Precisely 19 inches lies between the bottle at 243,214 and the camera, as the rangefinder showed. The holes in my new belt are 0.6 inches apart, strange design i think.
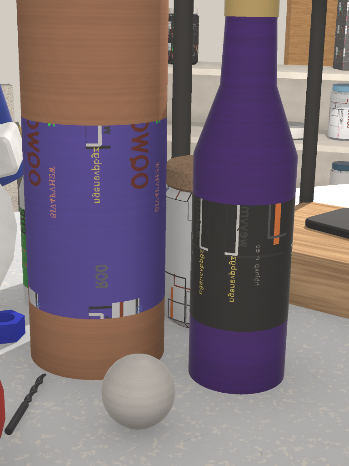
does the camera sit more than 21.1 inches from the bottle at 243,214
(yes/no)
no
